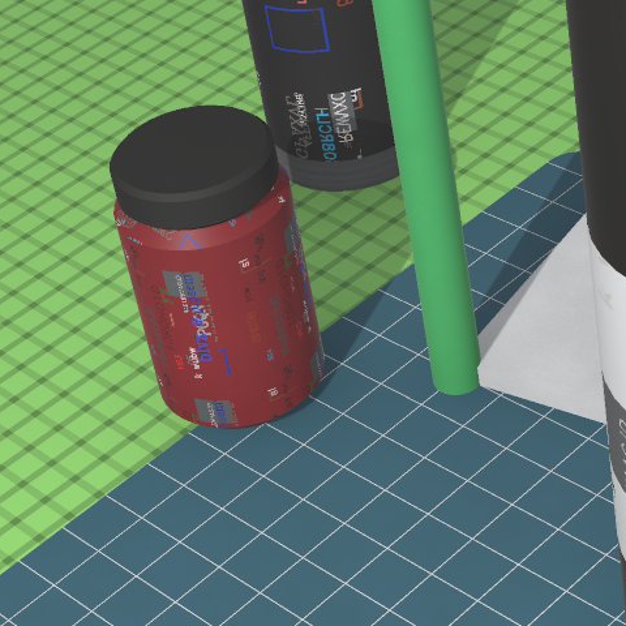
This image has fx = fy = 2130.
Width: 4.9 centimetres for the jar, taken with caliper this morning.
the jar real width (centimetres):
4.9
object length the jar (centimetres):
9.3
